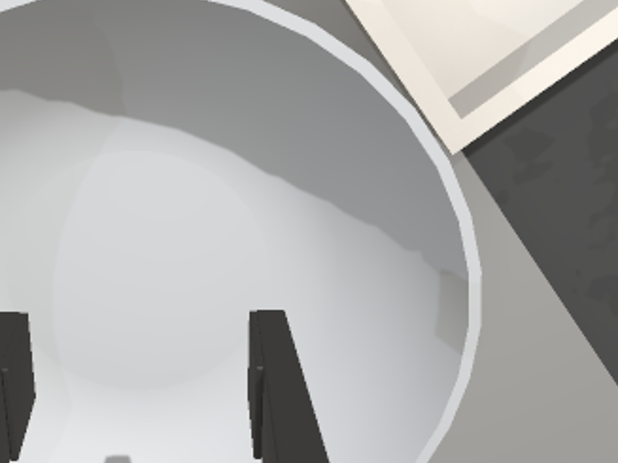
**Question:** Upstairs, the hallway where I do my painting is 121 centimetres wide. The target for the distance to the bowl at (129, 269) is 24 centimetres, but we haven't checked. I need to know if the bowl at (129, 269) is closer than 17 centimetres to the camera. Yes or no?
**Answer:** no

